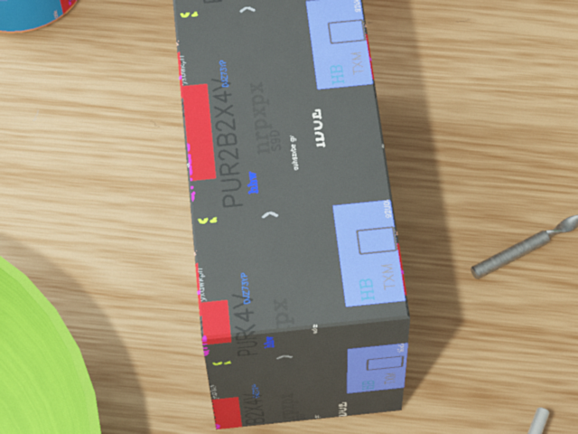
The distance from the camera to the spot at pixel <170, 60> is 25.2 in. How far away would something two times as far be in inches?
50.4 in
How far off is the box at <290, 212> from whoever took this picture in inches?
20.6 in
